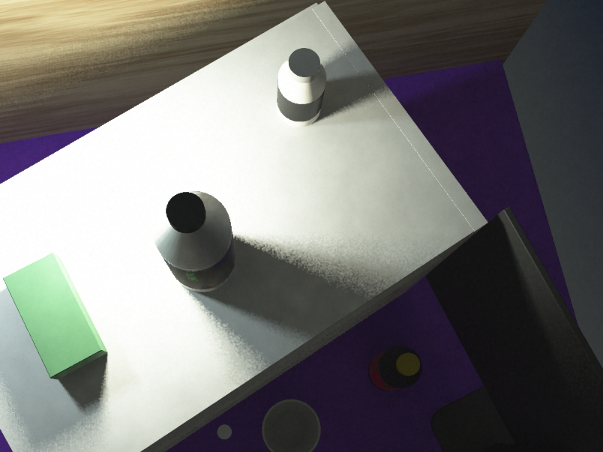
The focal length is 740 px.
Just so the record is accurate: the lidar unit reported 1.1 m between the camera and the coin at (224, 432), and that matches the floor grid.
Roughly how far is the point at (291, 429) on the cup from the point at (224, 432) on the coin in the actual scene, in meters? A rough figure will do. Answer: About 0.1 m.
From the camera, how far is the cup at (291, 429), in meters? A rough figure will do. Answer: About 1.1 m.
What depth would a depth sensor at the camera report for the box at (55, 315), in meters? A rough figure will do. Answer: About 0.68 m.
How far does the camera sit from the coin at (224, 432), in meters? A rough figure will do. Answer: 1.1 m.
